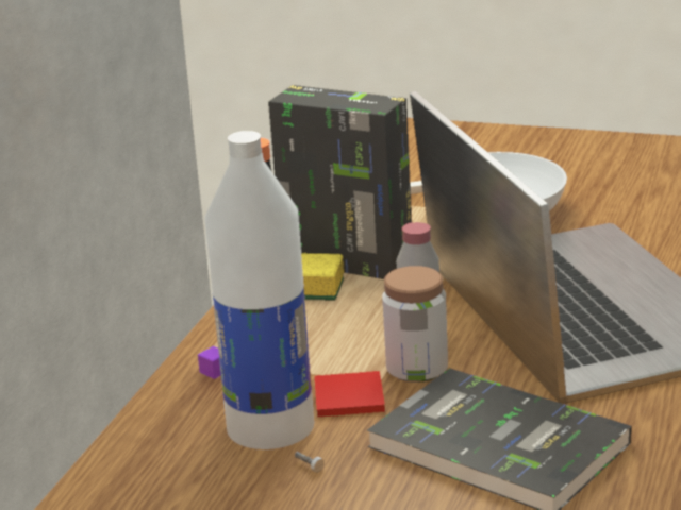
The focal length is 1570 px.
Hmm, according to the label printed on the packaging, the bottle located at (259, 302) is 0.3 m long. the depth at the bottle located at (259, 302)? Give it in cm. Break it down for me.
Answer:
Physical size ≈ 30.0 cm, as given
Edge pixels: (242, 132), (274, 447)
Size in pixels = √((274 − 242)² + (447 − 132)²) = 317 px
Distance from the camera = focal length × physical size ÷ size in pixels = 1570 × 30.0 ÷ 317 = 148.6 cm
